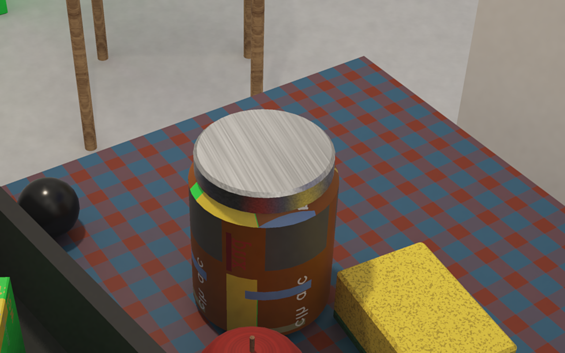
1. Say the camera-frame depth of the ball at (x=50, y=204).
It's roughly 60.6 cm from the lens.
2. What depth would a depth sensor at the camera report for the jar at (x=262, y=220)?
Somewhere near 50.8 cm.
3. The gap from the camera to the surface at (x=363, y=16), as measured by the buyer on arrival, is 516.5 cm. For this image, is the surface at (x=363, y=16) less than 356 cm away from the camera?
no
